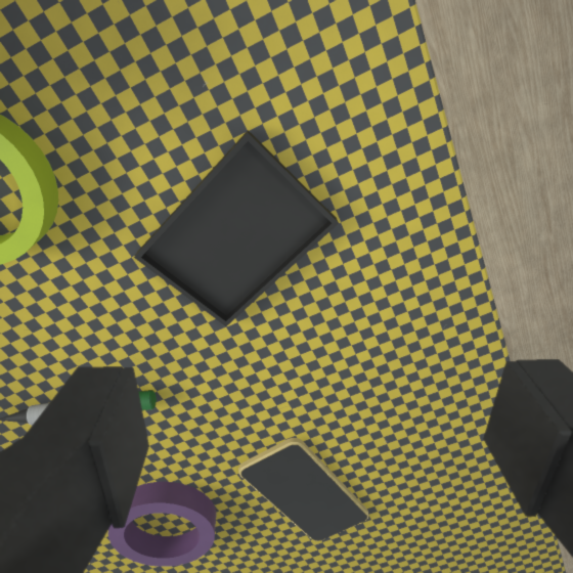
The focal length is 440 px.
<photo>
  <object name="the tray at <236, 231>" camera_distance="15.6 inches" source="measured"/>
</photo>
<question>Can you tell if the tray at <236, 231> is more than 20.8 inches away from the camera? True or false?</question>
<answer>false</answer>
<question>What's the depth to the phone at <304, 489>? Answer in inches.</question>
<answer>~22 inches</answer>
